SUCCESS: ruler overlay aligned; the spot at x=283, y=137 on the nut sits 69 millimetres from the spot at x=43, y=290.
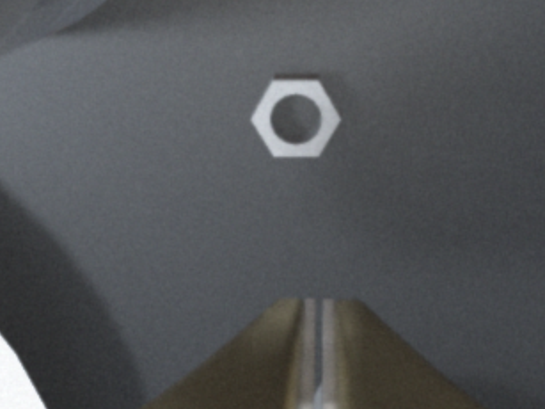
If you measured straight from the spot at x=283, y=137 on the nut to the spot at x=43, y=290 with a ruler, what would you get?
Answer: It comes to 69 millimetres.
